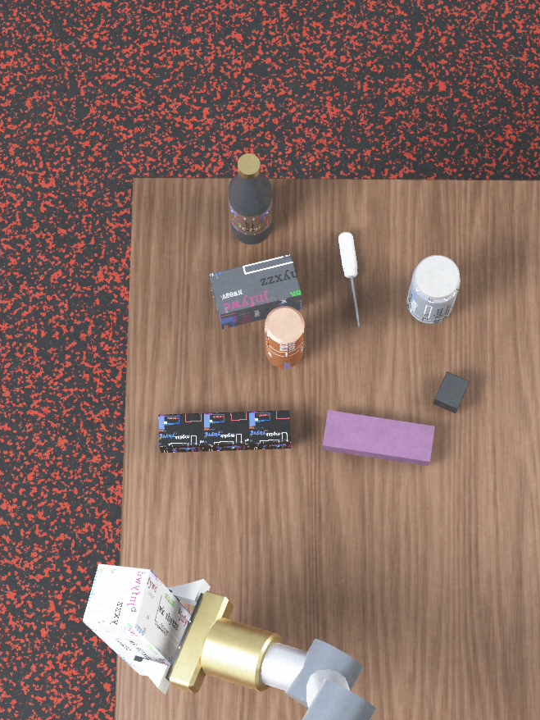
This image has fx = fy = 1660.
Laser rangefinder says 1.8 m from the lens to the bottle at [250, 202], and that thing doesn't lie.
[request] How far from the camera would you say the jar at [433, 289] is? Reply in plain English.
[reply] The jar at [433, 289] is at a depth of 1.8 m.
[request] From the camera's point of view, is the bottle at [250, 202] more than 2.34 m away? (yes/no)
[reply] no
